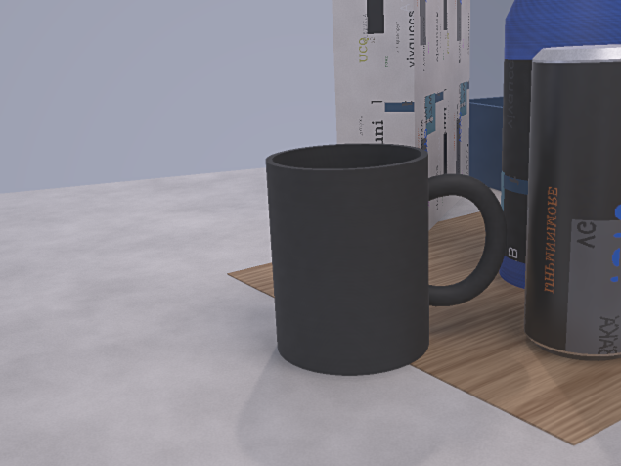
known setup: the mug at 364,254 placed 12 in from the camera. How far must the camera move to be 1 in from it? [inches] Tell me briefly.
That would be 11 in.
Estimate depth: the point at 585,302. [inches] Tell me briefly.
Seen from the camera, the point at 585,302 lies at a depth of 12.3 in.
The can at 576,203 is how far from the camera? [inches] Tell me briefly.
Along the camera's viewing axis, the can at 576,203 is 11.9 in out.
